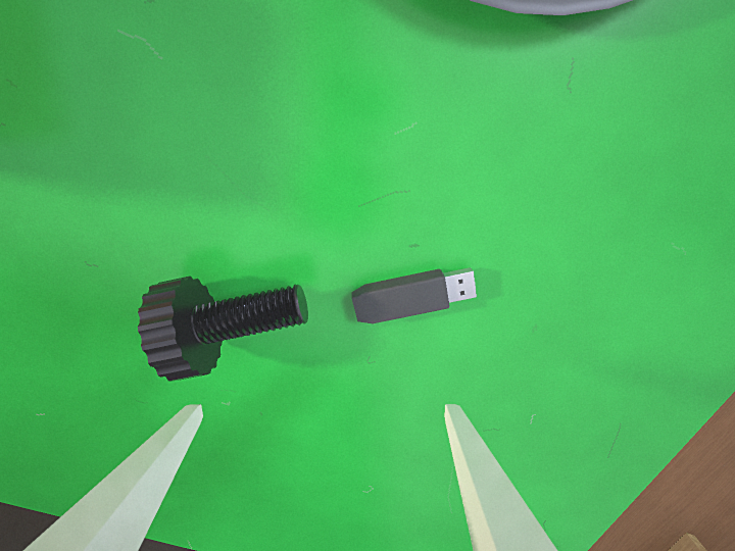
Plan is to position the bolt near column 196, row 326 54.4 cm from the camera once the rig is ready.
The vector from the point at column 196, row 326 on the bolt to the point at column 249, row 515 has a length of 13.4 cm.
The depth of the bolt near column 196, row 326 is 15 cm.
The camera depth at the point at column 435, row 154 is 15.5 cm.
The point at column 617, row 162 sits 15.8 cm from the camera.
